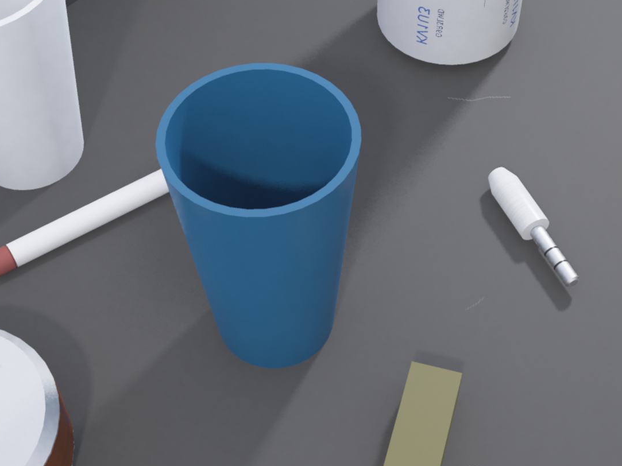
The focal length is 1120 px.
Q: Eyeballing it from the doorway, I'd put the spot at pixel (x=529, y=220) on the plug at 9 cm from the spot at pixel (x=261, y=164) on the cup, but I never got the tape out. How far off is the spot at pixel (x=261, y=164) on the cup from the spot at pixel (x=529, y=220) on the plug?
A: 12 cm
